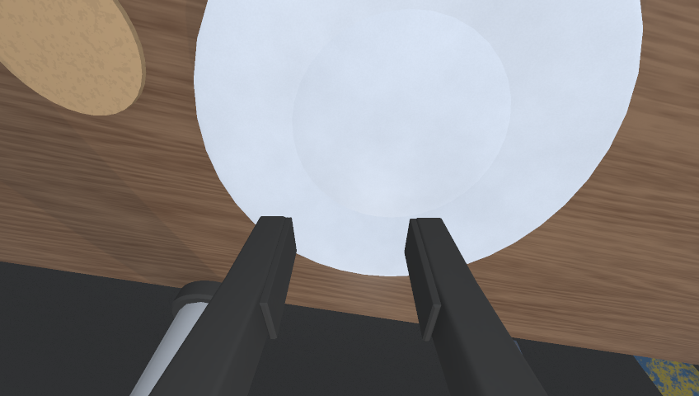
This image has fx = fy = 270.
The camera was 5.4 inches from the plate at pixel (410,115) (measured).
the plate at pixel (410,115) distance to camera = 5.4 inches
